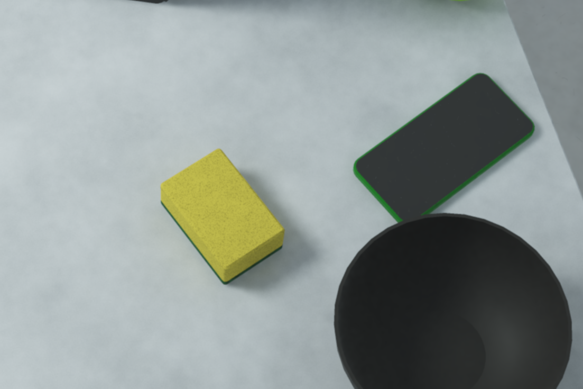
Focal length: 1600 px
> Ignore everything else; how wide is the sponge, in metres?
0.07 m
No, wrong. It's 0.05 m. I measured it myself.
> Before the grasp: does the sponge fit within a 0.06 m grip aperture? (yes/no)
Yes
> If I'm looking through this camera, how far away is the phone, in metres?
1.04 m
